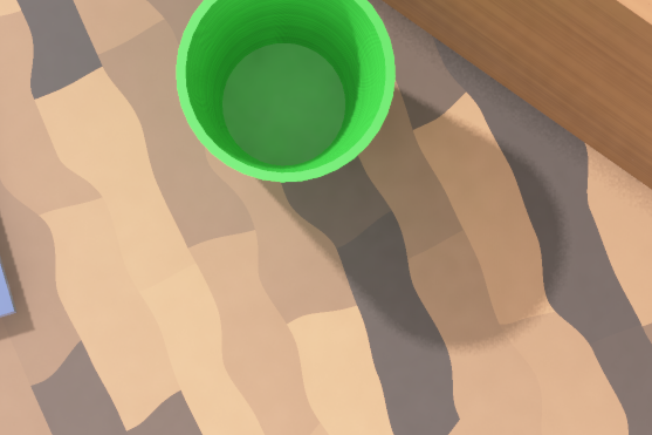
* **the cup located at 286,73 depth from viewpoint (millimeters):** 1130
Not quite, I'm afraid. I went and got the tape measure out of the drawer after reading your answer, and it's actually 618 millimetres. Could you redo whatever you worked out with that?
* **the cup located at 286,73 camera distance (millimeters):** 618
